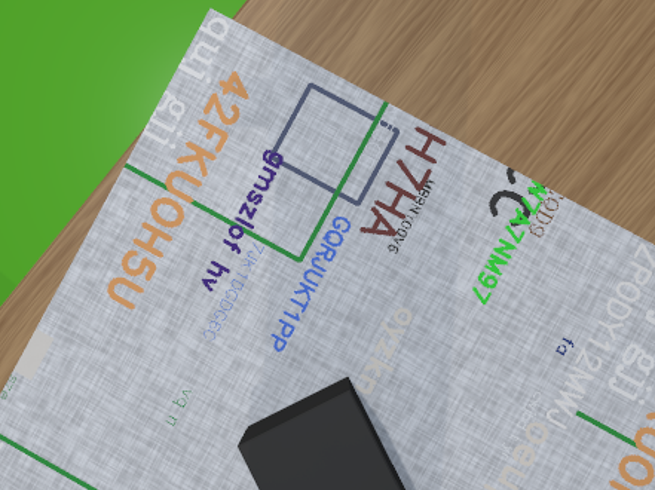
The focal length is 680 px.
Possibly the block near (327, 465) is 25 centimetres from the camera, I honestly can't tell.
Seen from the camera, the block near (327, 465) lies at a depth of 30.7 centimetres.
